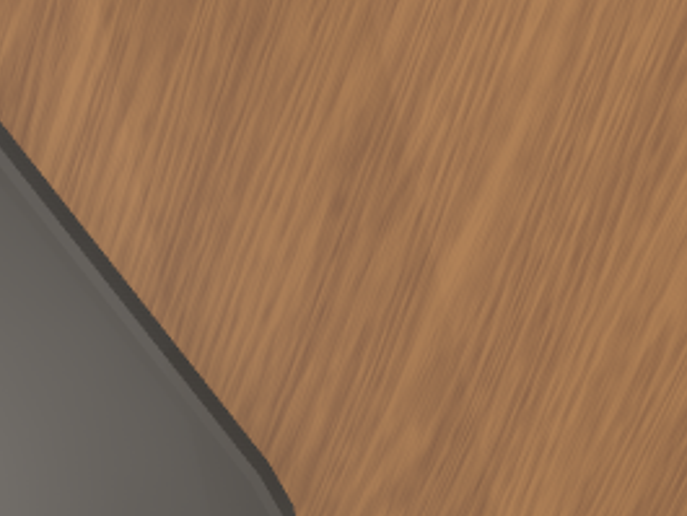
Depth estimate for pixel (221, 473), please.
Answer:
328 mm
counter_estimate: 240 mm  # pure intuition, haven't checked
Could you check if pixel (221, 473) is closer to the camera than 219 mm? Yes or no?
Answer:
No
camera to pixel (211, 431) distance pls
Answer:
318 mm
